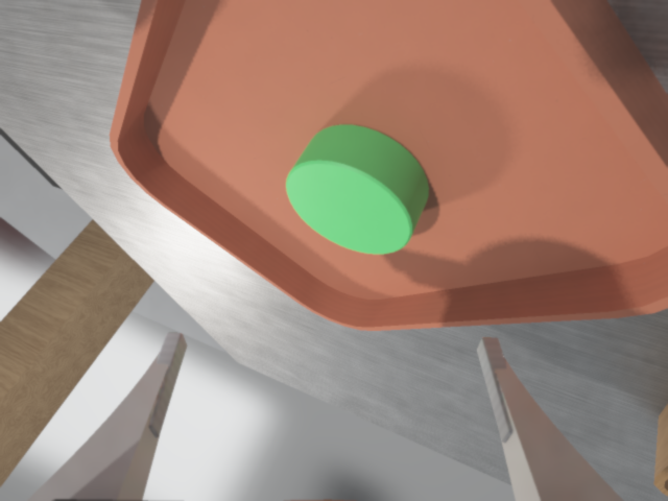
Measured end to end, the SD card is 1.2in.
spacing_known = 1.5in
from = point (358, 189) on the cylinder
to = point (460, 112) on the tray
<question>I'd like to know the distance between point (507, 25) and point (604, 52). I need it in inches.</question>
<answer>Approx. 0.9in.</answer>
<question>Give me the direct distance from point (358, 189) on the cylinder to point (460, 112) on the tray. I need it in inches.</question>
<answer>1.5in.</answer>
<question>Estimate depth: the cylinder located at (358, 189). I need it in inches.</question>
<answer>Approx. 5.4in.</answer>
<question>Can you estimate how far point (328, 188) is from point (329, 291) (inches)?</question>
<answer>Approx. 4.9in.</answer>
